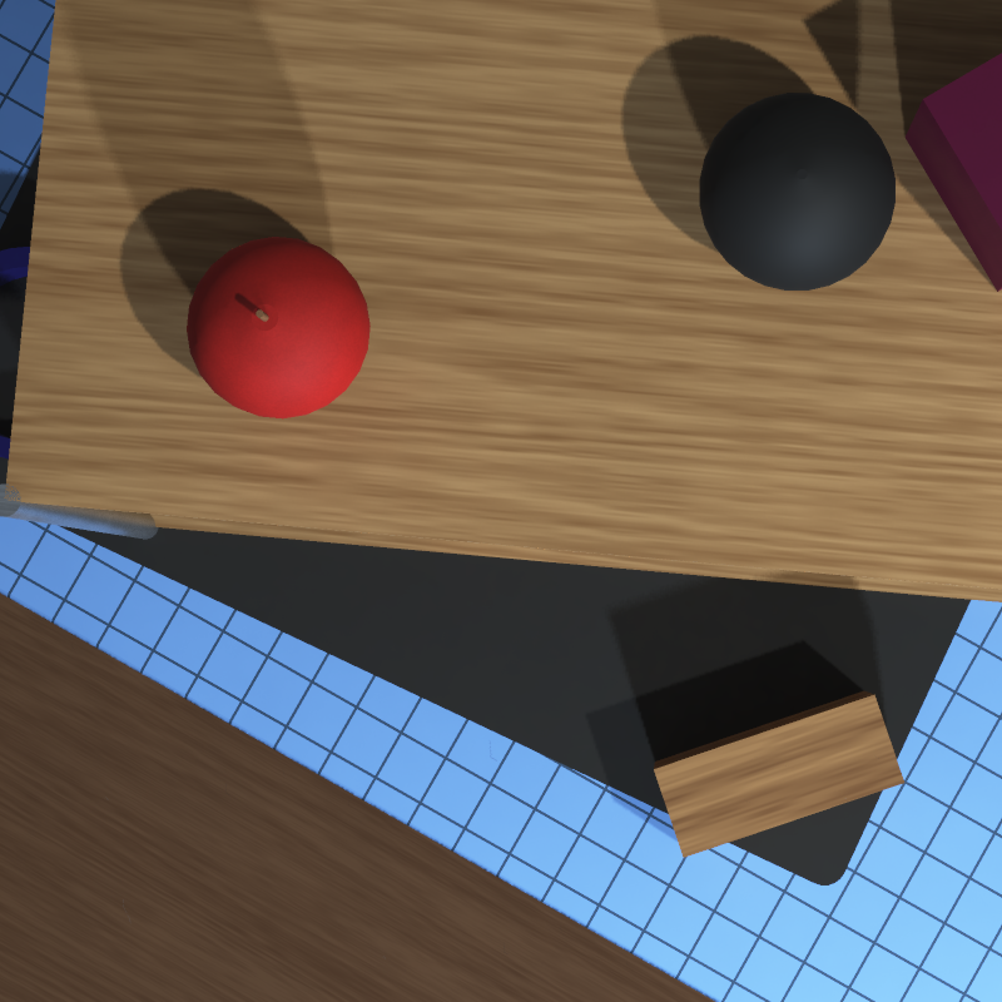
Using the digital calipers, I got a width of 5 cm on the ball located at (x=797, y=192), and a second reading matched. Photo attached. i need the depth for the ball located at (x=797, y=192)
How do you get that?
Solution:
Actual size = 5.0 cm (given)
Edge pixels: (699, 191), (894, 191)
Apparent size = 894 − 699 = 195 px
Focal length ≈ 2460 px
Depth = focal length × actual size ÷ apparent size = 2460 × 5.0 ÷ 195 = 63.1 cm
